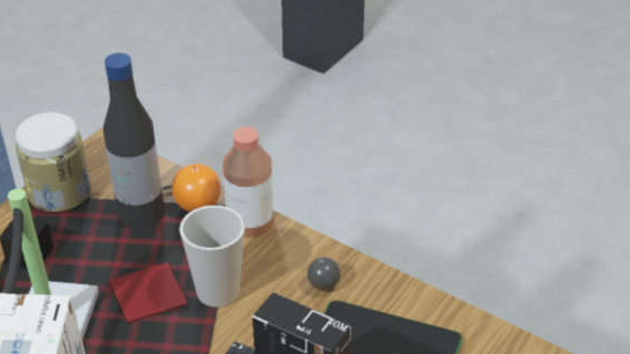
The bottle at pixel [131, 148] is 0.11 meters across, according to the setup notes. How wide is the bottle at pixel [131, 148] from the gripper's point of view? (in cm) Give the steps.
True size = 11.0 cm, as given
No estimate is needed, so the answer is 11.0 cm.
